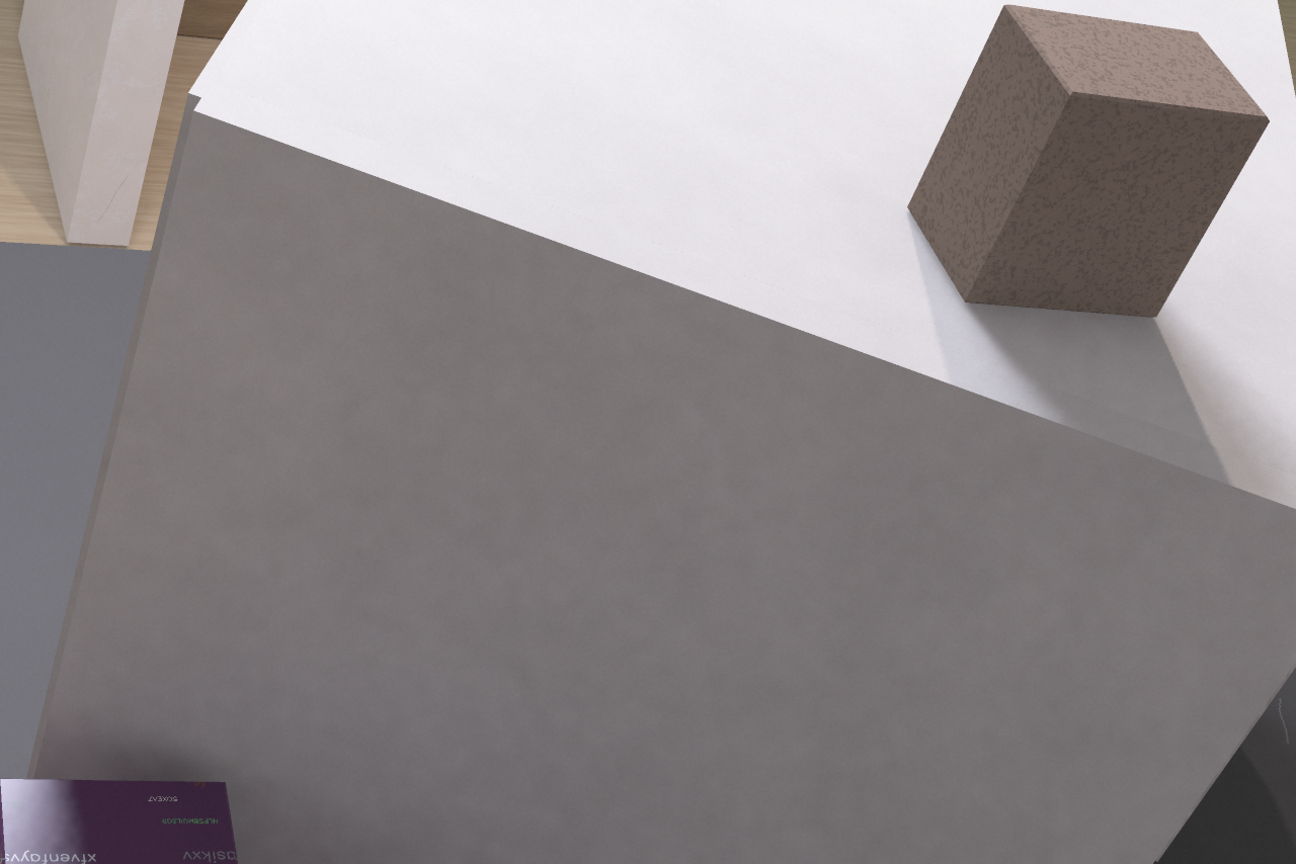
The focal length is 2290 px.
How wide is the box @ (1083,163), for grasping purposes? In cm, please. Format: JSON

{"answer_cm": 7.3}

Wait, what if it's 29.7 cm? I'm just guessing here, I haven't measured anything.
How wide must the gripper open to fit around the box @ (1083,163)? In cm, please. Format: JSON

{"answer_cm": 7.3}

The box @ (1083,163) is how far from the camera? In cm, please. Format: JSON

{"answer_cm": 56.9}

